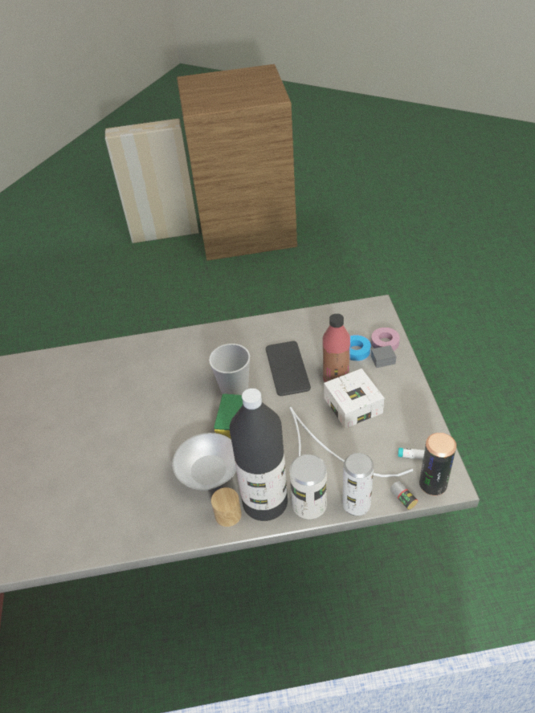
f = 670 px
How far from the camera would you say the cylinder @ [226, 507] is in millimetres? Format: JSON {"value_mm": 1222}
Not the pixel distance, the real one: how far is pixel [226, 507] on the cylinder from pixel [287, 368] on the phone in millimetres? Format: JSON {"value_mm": 399}
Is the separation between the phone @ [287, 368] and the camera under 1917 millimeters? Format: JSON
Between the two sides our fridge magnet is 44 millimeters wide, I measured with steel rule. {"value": true}
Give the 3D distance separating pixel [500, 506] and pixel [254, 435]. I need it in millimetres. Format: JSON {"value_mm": 1272}
